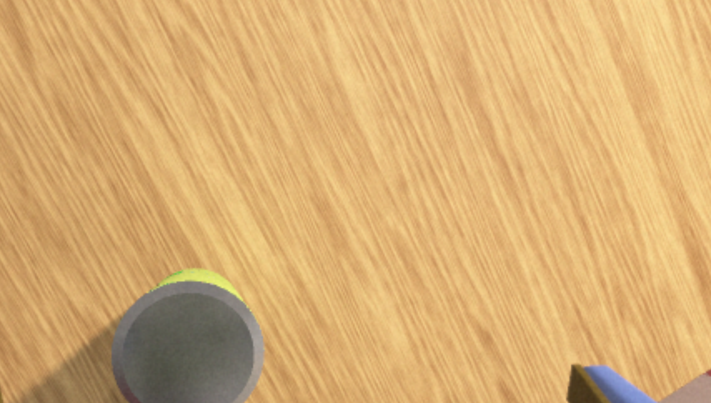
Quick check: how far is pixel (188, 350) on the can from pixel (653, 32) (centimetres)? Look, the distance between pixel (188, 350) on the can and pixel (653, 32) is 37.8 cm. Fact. Straight line: 37.8 cm.
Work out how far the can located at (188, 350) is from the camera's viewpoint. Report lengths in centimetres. The depth is 19.8 cm.
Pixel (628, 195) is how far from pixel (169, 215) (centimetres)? Straight line: 30.1 cm.
